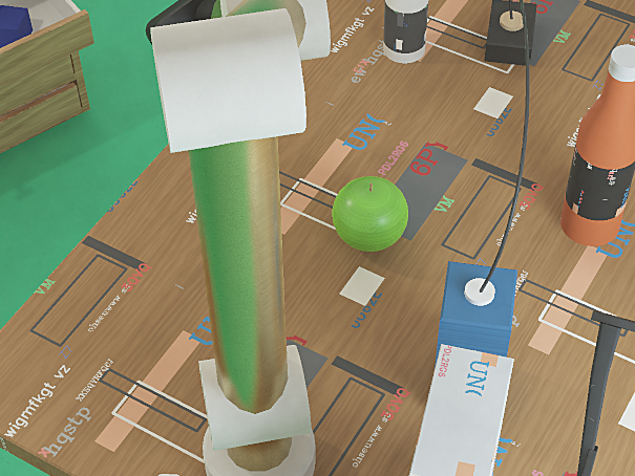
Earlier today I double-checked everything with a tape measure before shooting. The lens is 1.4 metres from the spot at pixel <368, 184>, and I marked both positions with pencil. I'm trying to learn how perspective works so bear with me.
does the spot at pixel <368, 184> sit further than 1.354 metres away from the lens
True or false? true
